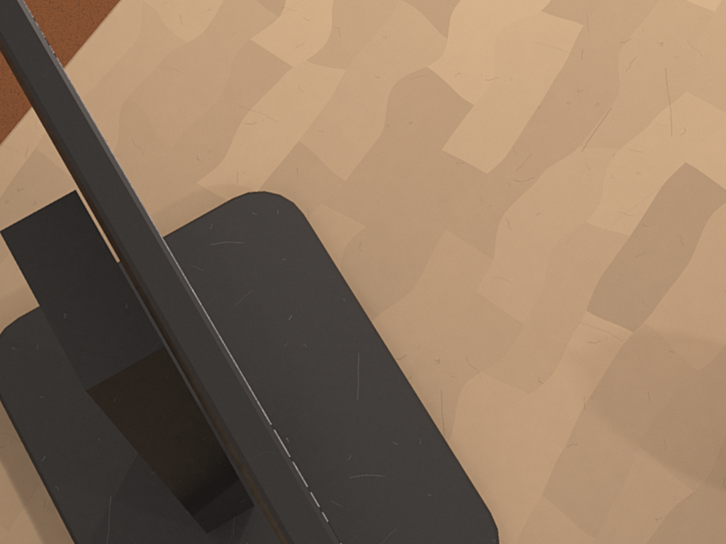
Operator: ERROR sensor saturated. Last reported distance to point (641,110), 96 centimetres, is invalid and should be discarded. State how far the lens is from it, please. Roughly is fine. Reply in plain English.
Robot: Seen from the camera, point (641,110) lies at a depth of 73 centimetres.
